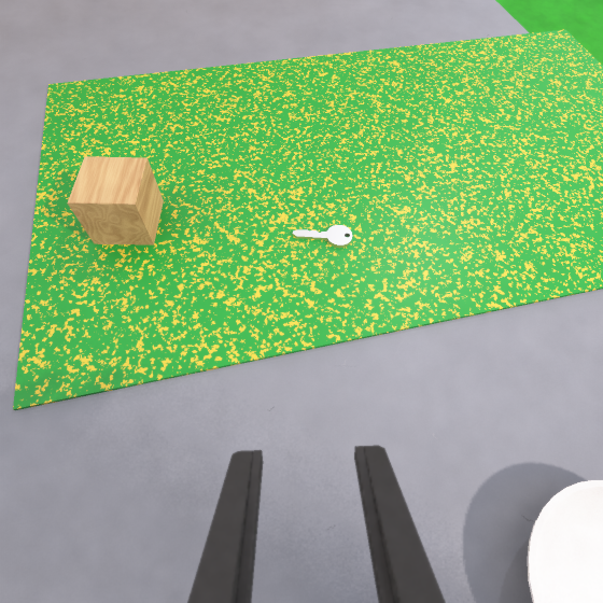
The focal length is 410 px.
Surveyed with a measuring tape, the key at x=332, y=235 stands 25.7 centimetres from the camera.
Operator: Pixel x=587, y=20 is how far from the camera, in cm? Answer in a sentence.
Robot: Measured from the camera, pixel x=587, y=20 is 151.6 centimetres away.
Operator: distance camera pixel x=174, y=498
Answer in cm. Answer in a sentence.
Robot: The camera is separated from pixel x=174, y=498 by 18.6 centimetres.
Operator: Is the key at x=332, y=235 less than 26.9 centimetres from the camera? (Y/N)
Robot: Y.
